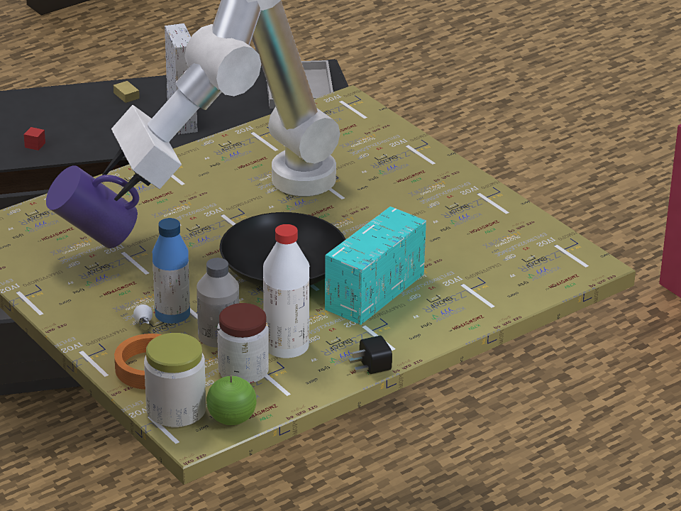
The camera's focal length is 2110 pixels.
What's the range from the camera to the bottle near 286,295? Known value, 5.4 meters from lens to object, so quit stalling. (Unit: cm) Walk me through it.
Depth ≈ 540.0 cm, as given
Answer: 540.0 cm
